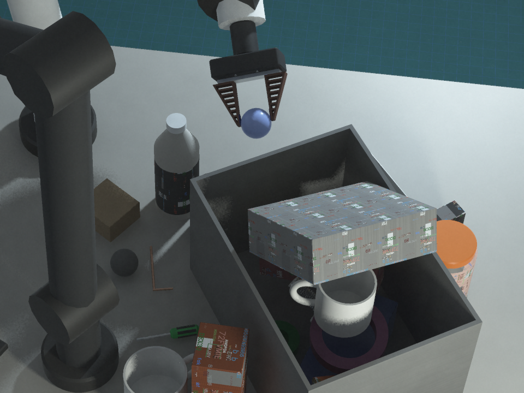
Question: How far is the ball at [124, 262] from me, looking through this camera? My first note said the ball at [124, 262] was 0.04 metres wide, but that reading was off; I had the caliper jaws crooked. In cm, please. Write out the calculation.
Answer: Real size ~ 4.2 cm
Edges: (111, 268), (136, 256)
Size in the image = sqrt((136 - 111)**2 + (268 - 256)**2) = 28 px
Focal length ~ 1490 px
Distance = focal length * real size / size in the image = 1490 * 4.2 / 28 = 223.5 cm
